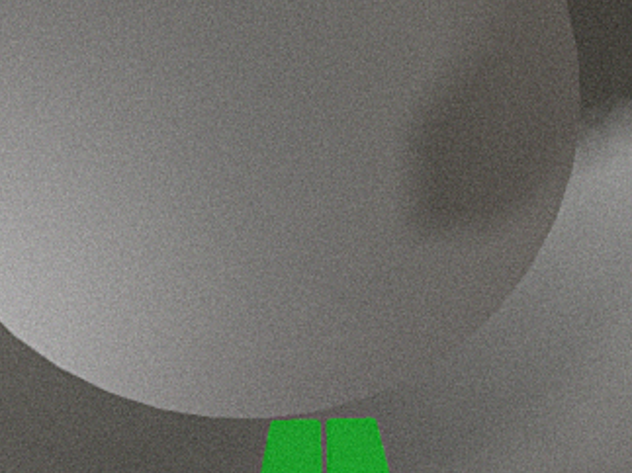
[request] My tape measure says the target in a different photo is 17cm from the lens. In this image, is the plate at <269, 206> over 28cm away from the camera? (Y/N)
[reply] N
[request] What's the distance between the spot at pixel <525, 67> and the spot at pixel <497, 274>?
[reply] 4cm
